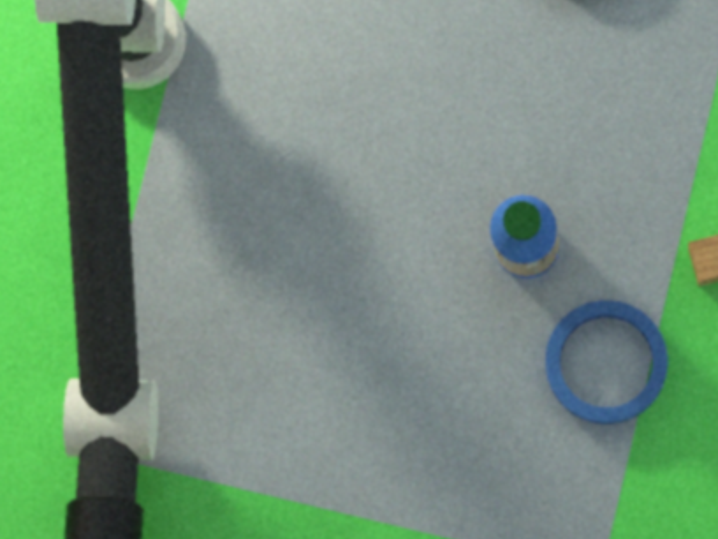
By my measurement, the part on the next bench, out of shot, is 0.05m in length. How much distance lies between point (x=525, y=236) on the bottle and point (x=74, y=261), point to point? 0.35m
